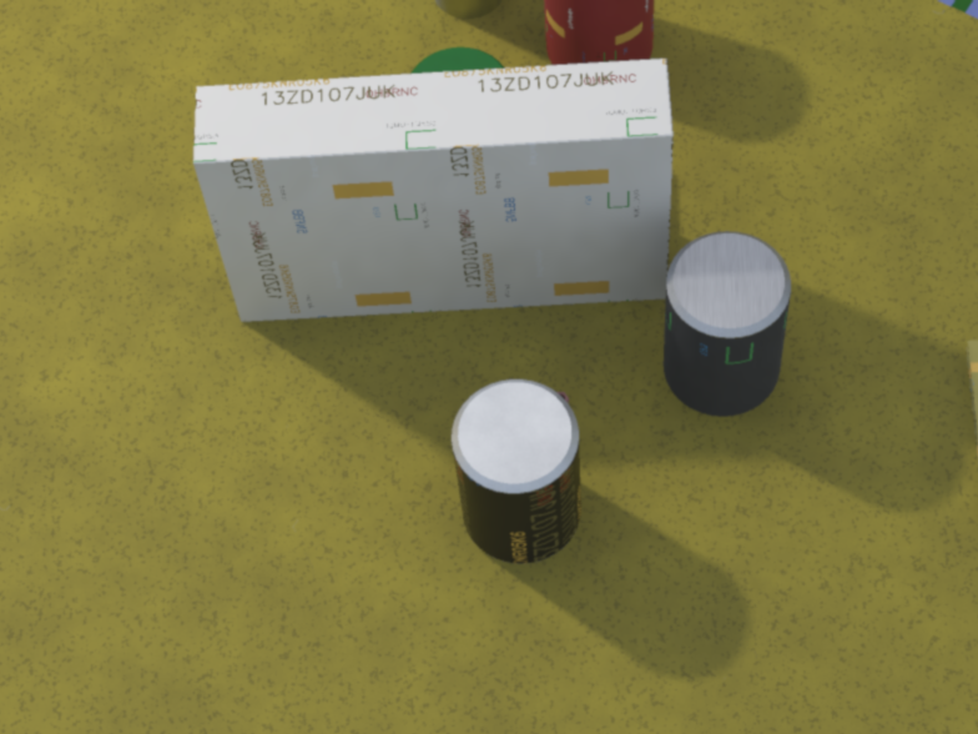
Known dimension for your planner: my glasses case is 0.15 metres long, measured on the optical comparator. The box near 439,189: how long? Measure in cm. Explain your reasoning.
Depth ≈ 132.3 cm
Endpoints: (207, 206), (670, 178)
Span in the image = √((670 − 207)² + (206 − 178)²) = 464 px
Focal length ≈ 2210 px
Physical span = depth × span in the image ÷ focal length = 132.3 × 464 ÷ 2210 = 27.8 cm
